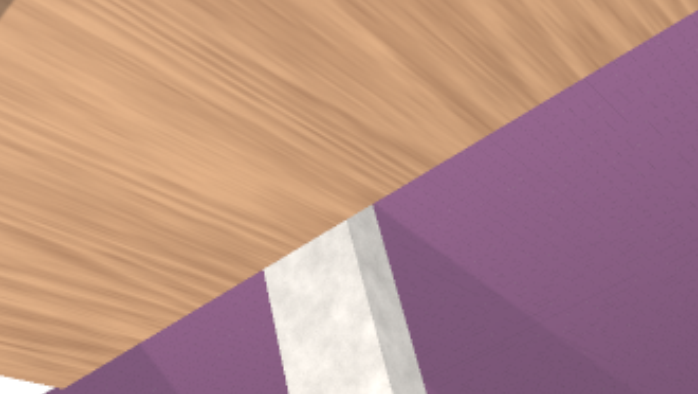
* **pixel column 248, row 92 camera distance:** 0.32 m
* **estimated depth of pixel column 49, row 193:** 0.34 m
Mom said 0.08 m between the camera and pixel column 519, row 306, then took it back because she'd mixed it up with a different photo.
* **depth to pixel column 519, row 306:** 2.67 m
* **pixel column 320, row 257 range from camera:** 1.92 m
